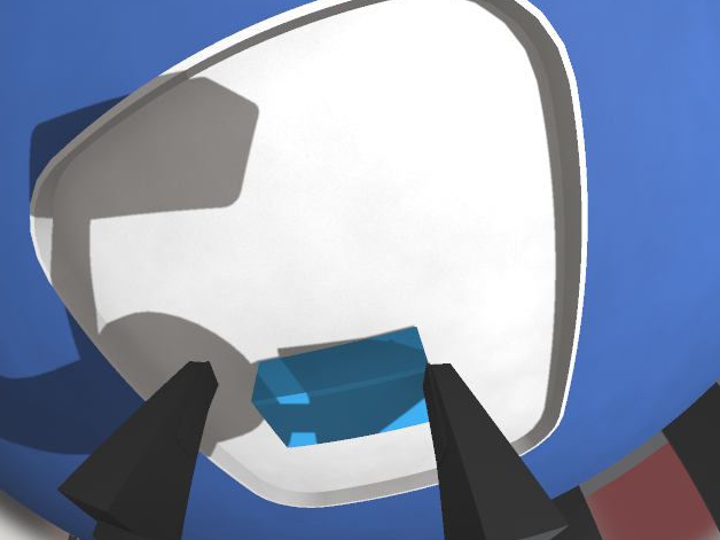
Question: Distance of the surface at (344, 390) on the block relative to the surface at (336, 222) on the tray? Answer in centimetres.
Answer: ~5.6 cm

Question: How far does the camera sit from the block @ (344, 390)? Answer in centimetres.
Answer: ~11 cm

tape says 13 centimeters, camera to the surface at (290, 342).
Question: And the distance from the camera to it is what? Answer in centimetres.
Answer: 13 cm

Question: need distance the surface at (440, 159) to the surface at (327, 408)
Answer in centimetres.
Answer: ~9.5 cm

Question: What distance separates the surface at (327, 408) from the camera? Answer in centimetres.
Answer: ~11.6 cm

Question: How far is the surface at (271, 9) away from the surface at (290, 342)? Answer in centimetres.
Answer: ~11.8 cm

